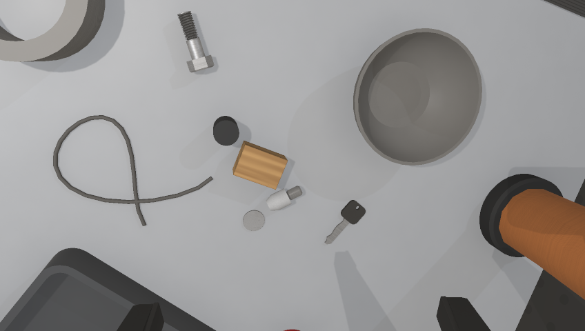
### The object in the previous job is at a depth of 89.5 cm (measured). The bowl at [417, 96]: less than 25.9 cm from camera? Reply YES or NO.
NO

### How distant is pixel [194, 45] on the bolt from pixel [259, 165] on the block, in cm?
around 11.6 cm

